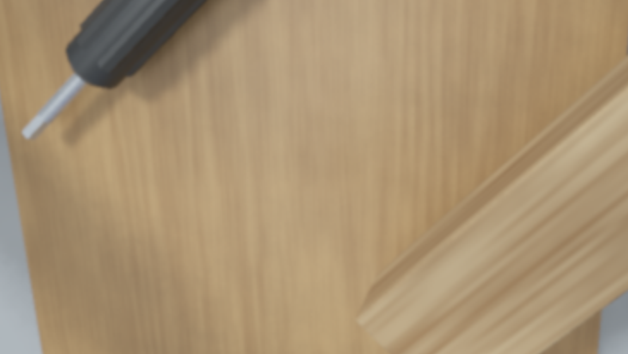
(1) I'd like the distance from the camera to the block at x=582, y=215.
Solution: Depth: 6.2 inches.
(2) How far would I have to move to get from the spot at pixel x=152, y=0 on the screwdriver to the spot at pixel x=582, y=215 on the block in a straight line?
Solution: 5.2 inches or so.
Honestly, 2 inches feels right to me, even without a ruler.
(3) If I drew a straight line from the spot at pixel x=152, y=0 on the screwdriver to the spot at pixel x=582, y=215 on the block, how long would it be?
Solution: The distance is about 5.2 inches.
